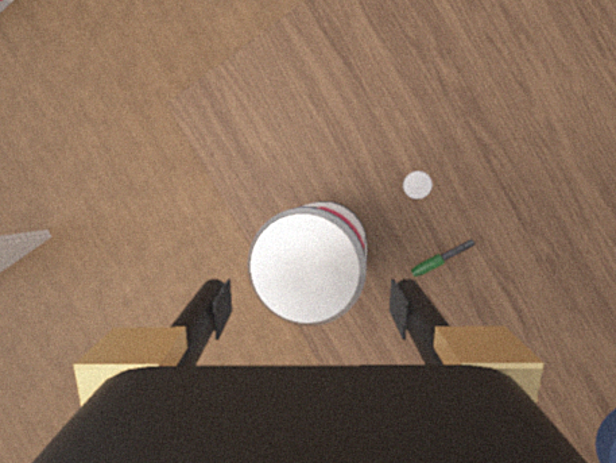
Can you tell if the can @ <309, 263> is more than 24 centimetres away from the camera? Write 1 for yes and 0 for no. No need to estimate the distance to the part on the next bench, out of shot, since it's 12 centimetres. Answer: 0
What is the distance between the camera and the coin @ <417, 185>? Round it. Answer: 28 centimetres
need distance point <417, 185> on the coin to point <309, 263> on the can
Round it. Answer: 14 centimetres
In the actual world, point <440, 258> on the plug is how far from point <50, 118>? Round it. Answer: 167 centimetres
